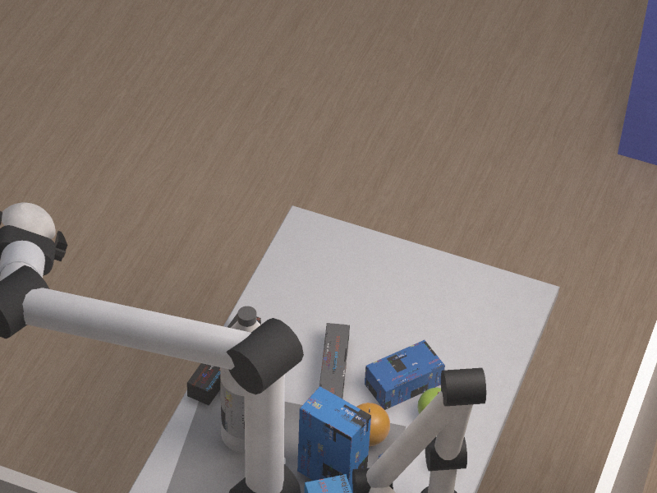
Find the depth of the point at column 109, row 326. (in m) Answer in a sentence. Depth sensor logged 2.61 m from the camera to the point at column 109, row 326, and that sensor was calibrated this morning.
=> The point at column 109, row 326 sits 2.61 m from the camera.
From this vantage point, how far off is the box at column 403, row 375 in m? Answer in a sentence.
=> Along the camera's viewing axis, the box at column 403, row 375 is 3.04 m out.
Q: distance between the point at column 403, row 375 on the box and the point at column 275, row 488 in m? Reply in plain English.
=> Straight-line distance, the point at column 403, row 375 on the box to the point at column 275, row 488: 0.37 m.
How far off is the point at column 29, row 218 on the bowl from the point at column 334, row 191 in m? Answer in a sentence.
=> As the crow flies, the point at column 29, row 218 on the bowl to the point at column 334, row 191 is 1.42 m.
